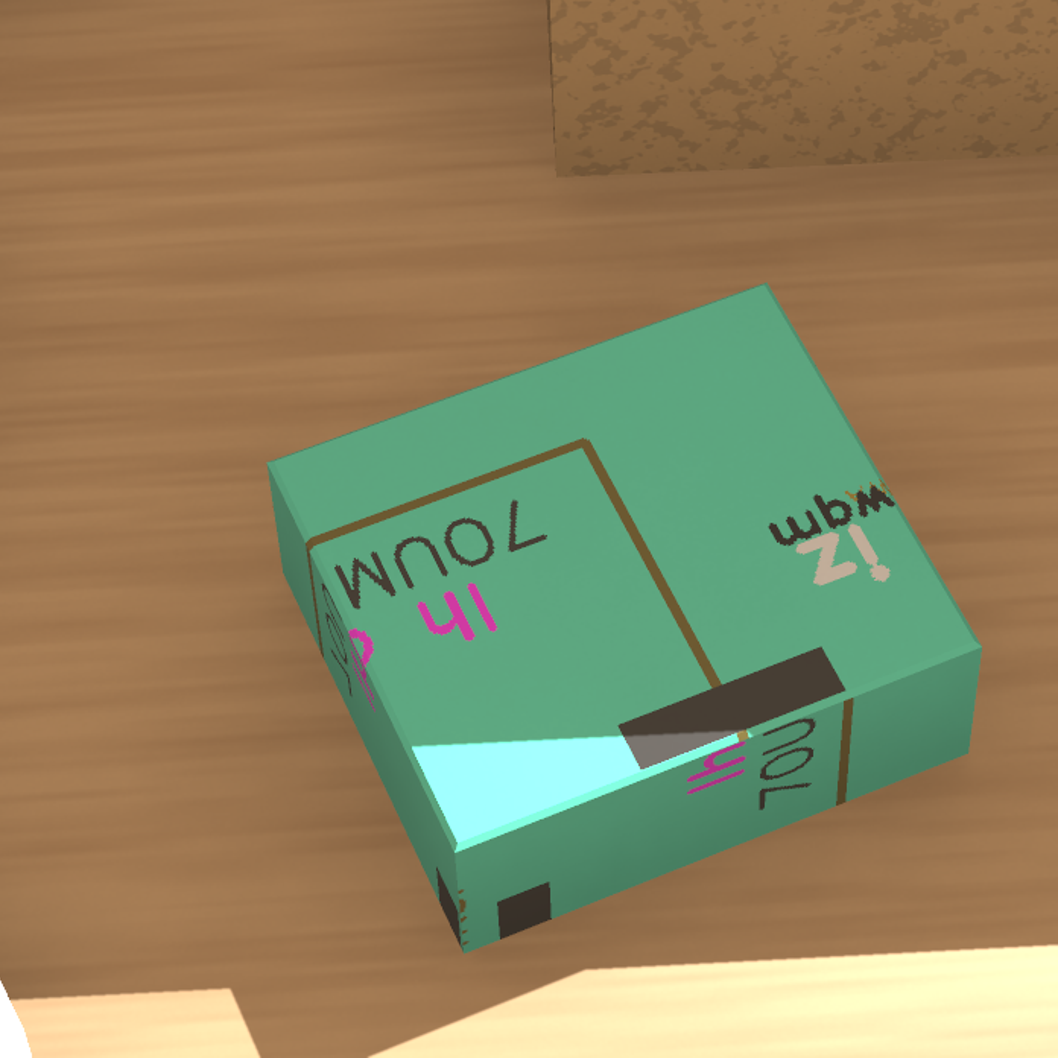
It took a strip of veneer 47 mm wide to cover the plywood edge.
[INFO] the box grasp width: 81 mm
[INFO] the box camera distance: 520 mm
